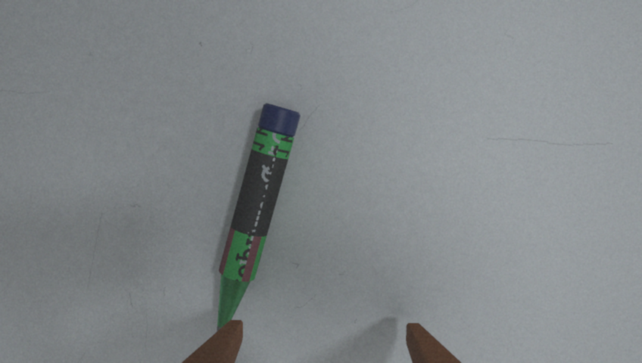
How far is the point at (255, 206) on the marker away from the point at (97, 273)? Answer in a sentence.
It comes to 10 cm.
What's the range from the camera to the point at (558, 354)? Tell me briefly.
Estimated at 17 cm.
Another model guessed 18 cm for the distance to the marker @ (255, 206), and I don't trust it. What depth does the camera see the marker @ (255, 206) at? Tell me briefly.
Roughly 19 cm from the viewpoint.
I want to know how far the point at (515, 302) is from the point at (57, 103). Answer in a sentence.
The distance is about 23 cm.
